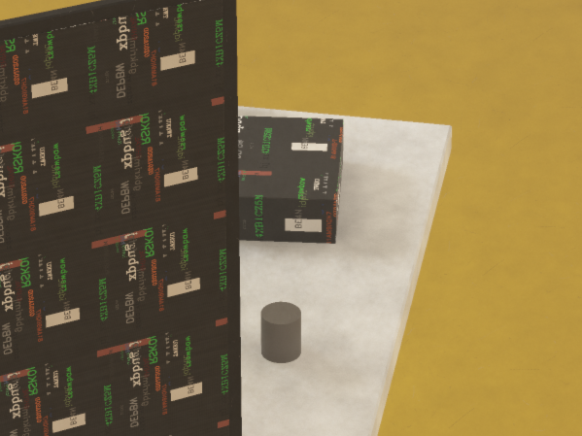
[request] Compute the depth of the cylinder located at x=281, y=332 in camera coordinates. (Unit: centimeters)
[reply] 195 cm.
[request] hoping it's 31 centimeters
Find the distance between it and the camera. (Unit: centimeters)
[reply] 195 cm.
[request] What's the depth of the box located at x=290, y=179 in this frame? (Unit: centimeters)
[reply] 213 cm.
